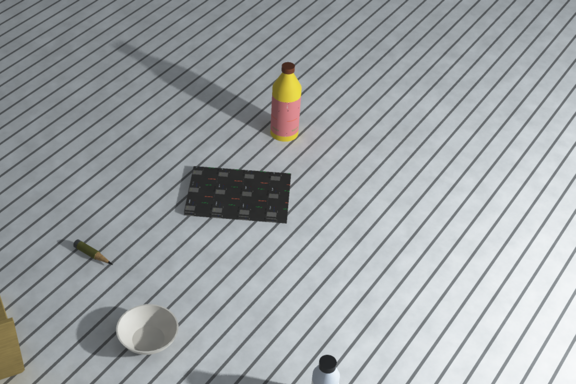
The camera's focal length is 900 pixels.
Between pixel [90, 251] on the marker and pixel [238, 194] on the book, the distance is 1.2 ft.
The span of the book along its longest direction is 0.7 ft.
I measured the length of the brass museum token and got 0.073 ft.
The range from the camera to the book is 6.5 ft.
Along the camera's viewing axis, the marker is 6.1 ft out.
